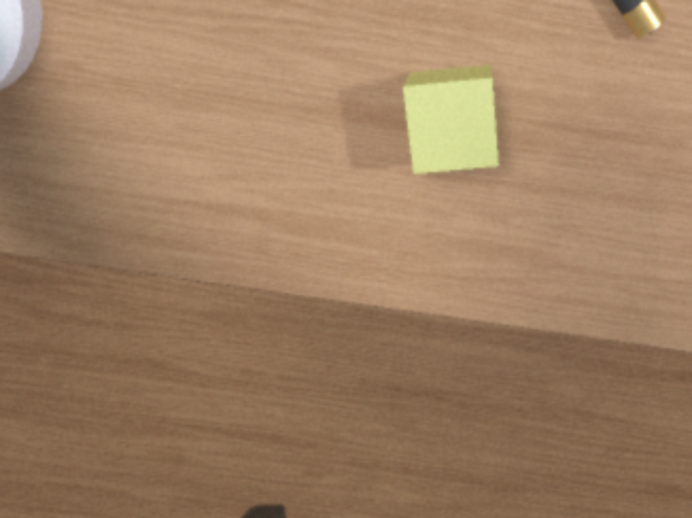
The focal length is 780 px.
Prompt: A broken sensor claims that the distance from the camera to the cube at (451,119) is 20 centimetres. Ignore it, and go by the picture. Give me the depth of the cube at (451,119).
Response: 32.9 centimetres, roughly.

